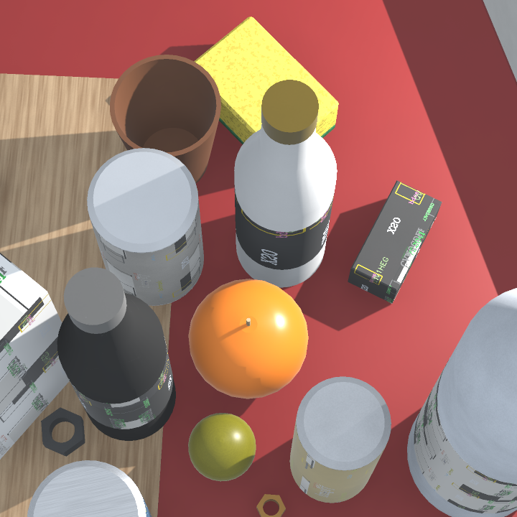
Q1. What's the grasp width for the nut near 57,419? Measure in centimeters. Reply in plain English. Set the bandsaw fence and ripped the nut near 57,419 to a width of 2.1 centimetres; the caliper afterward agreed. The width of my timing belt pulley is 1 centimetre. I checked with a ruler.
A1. 2.1 centimetres wide.

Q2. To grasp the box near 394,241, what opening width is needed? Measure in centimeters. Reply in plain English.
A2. 2.5 centimetres

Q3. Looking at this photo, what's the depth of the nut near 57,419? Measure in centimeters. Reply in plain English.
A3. 67 centimetres.

